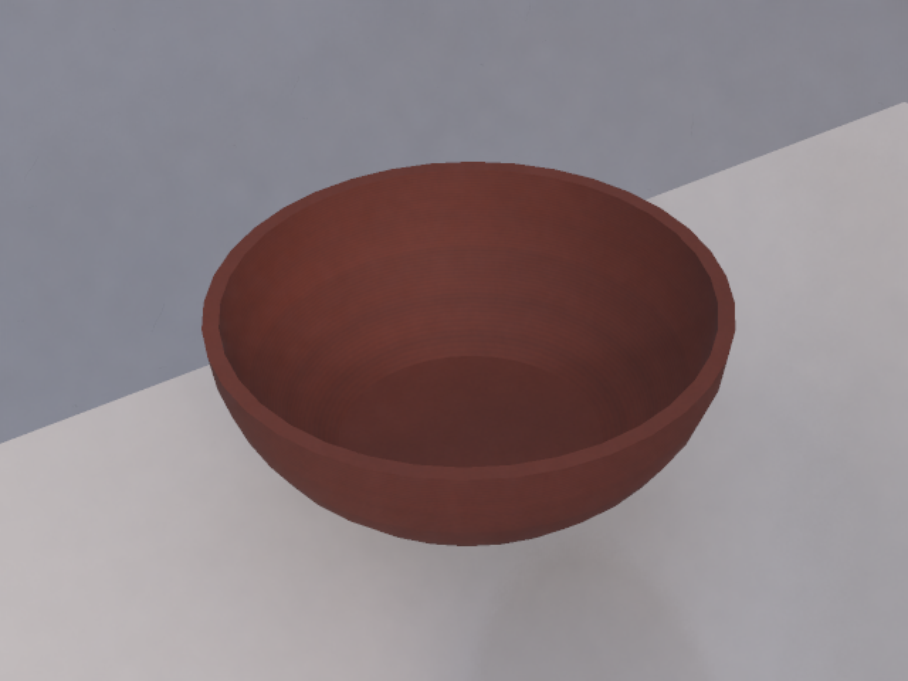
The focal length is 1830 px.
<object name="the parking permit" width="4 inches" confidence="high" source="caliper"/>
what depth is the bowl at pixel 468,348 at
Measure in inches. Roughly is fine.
14 inches.
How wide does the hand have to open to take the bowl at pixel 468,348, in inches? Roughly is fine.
4 inches.
